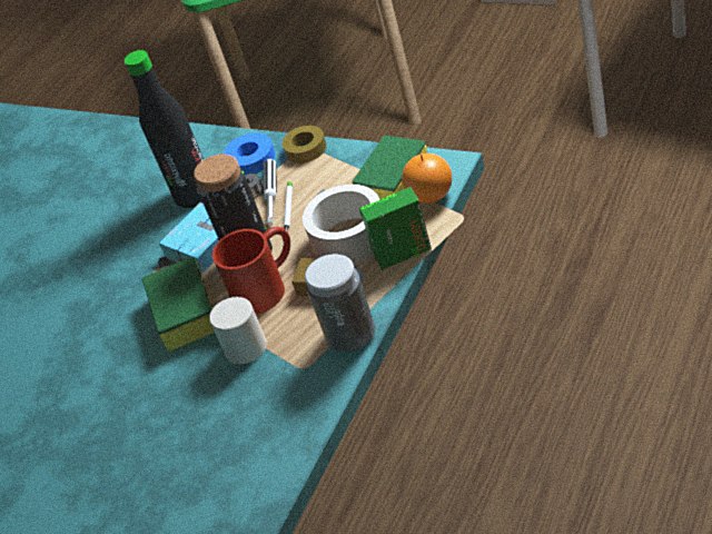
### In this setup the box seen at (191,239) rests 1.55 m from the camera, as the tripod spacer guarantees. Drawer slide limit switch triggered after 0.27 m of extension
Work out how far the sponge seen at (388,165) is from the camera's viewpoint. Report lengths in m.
about 1.57 m

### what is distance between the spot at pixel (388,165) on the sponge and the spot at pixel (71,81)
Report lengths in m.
about 1.91 m

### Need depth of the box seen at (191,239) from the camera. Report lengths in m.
1.55 m

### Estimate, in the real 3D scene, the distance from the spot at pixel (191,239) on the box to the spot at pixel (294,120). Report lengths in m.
about 1.37 m

